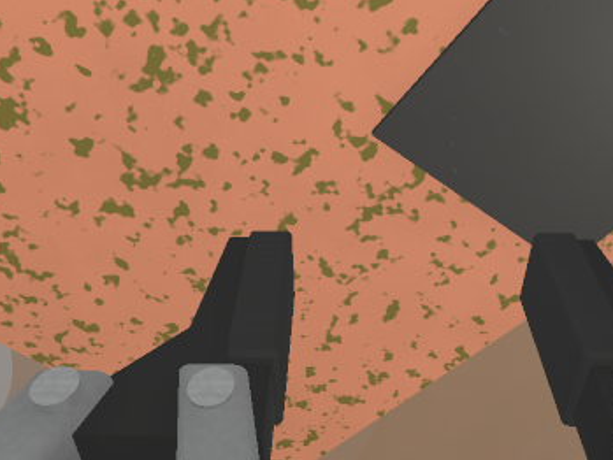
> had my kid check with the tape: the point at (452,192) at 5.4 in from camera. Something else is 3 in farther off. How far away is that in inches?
8.4 in.
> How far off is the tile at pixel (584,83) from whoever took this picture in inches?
Approximately 4.6 in.
